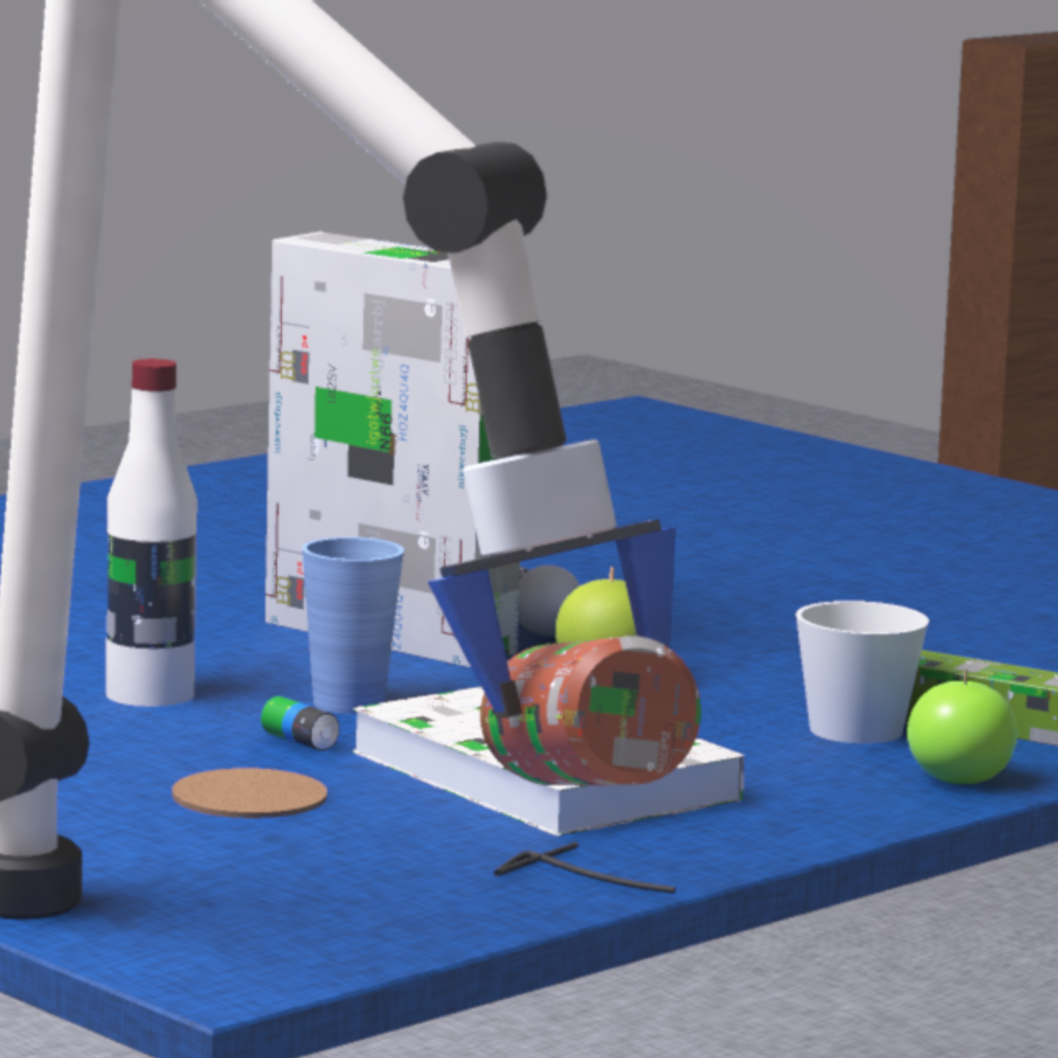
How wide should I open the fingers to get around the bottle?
0.06 m
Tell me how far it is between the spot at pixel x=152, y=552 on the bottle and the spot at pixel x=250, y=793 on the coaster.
0.25 m
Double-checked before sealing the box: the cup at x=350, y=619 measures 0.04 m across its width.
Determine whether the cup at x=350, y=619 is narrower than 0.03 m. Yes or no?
no
